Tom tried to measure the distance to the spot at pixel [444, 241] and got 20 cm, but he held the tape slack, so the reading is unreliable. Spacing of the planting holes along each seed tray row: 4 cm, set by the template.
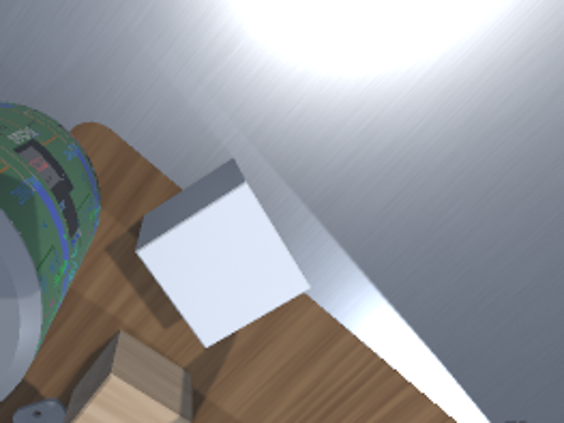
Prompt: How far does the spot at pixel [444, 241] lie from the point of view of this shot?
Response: approximately 25.2 cm

